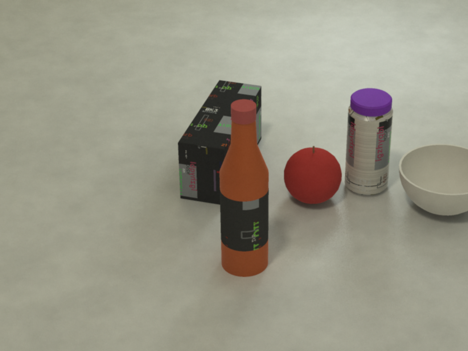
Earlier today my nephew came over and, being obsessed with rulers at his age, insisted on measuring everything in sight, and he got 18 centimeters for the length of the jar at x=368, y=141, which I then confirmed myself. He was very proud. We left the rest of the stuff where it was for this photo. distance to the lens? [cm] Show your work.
Actual span = 18.0 cm (your figure)
Endpoints: (365, 195), (372, 88)
Span in the image = √((372 - 365)² + (195 - 88)²) = 107 px
Focal length ≈ 1140 px
Distance = focal length · actual span / span in the image = 1140 · 18.0 / 107 = 191.8 cm
